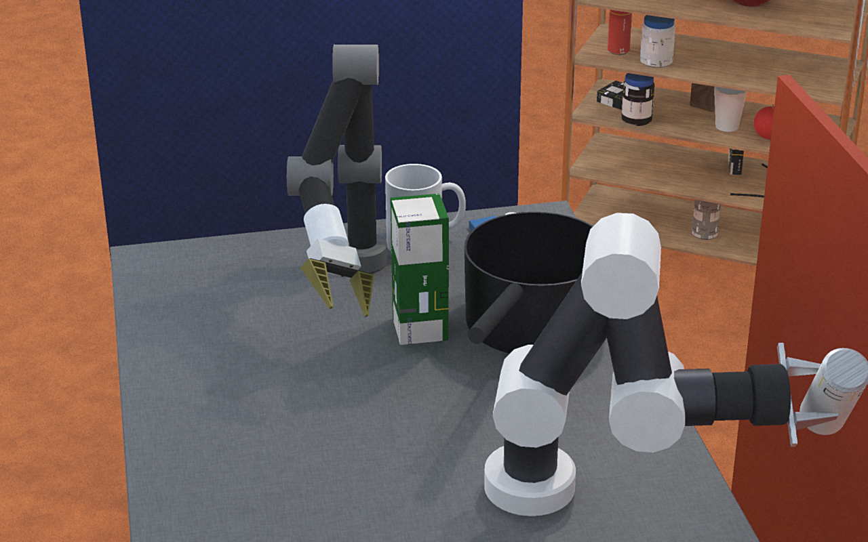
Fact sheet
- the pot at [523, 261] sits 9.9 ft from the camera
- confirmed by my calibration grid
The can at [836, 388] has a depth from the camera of 7.5 ft.
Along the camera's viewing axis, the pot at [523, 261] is 9.9 ft out.
